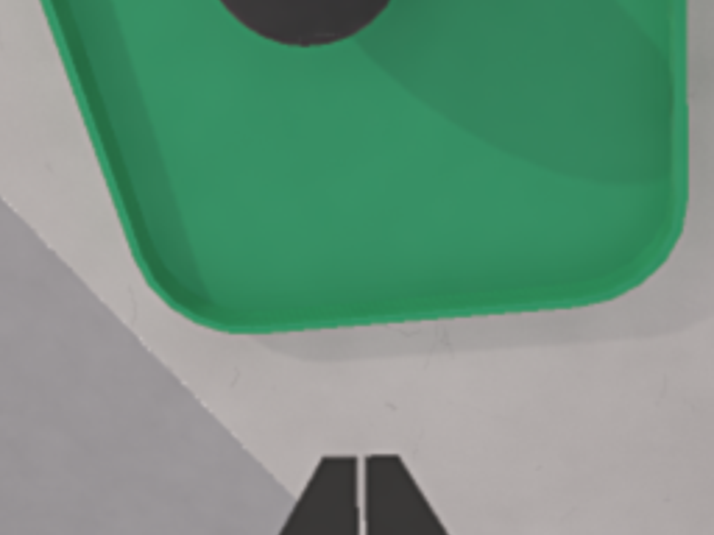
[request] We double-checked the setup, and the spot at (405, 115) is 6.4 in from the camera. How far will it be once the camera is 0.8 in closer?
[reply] 5.6 in
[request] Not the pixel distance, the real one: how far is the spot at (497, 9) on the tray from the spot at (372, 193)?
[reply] approx. 1.6 in
